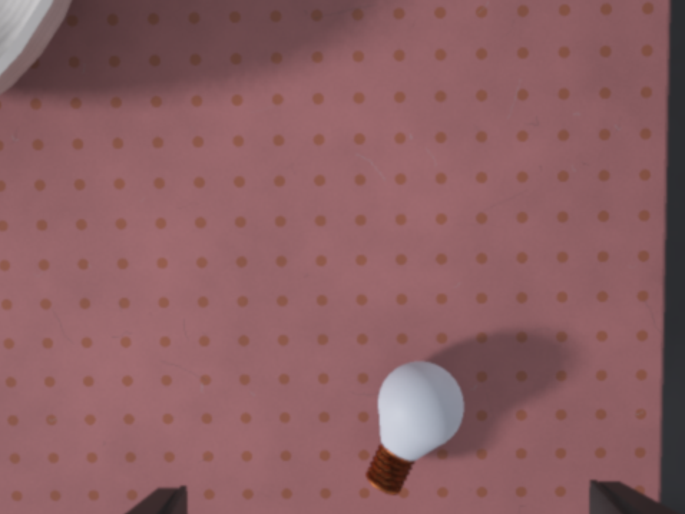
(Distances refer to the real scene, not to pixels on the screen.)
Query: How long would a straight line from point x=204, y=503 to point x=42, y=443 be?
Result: 6.6 cm
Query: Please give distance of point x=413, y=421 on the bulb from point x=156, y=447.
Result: 10.1 cm
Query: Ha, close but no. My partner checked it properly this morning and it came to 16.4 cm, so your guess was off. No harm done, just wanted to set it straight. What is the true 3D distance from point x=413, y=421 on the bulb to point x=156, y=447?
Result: 16.4 cm
